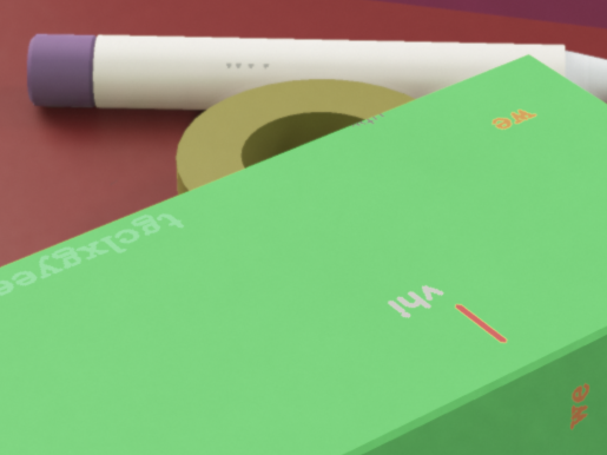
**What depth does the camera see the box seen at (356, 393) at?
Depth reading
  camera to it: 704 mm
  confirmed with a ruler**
704 mm

